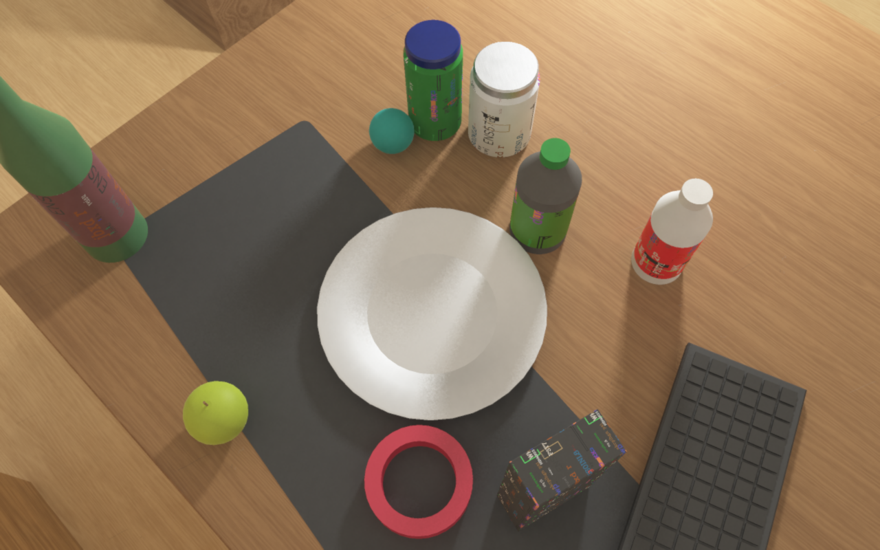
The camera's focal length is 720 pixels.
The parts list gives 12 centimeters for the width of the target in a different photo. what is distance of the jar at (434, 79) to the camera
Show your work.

Physical span ≈ 6.6 cm
Opposite edges: (405, 80), (462, 80)
Span in the image = 462 - 405 = 57 px
Depth = focal length * physical span / span in the image = 720 * 6.6 / 57 = 83.4 cm
